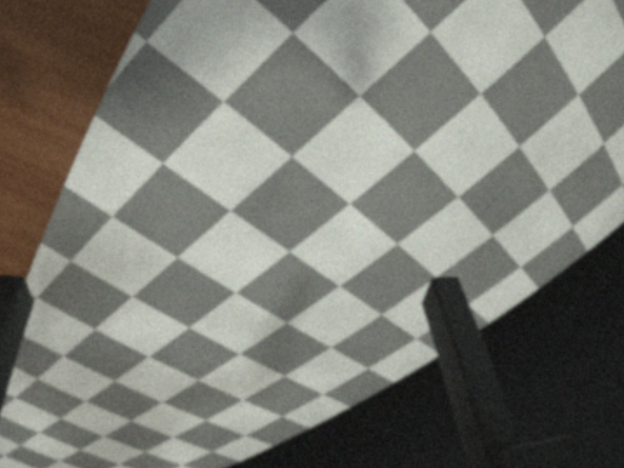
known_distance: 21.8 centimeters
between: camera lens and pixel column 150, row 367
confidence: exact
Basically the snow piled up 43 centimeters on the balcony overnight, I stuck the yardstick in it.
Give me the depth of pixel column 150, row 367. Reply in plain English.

Relative to the camera, pixel column 150, row 367 sits at a depth of 21.8 centimeters.

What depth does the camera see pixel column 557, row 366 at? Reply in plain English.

Measured from the camera, pixel column 557, row 366 is 25.3 centimeters away.

